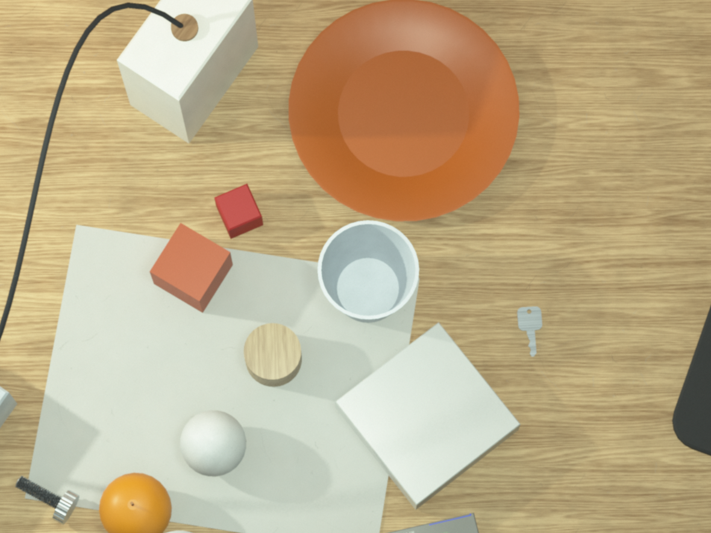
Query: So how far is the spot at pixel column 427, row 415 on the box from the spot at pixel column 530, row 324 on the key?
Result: 0.13 metres
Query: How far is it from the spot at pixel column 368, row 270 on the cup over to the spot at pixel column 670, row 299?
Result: 0.27 metres
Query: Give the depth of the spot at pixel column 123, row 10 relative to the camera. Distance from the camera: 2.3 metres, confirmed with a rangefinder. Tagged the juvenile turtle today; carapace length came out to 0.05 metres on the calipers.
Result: 2.3 metres
